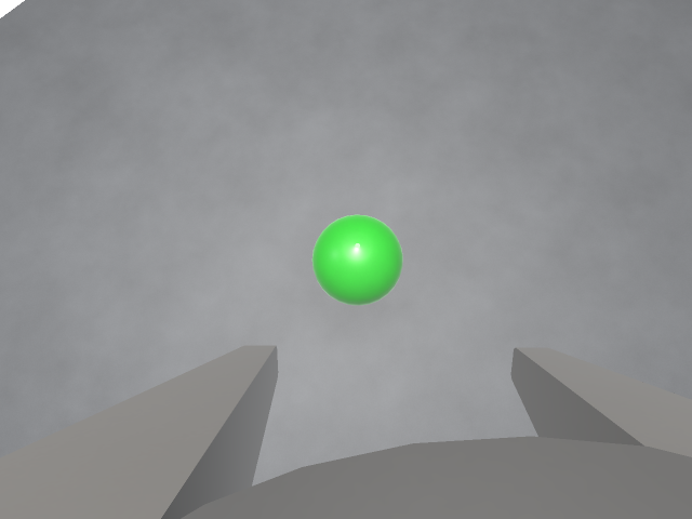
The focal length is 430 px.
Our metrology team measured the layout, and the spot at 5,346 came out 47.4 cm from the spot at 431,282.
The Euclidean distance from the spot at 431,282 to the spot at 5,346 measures 47.4 cm.
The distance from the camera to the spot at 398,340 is 46.6 cm.
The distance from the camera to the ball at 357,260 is 39.8 cm.
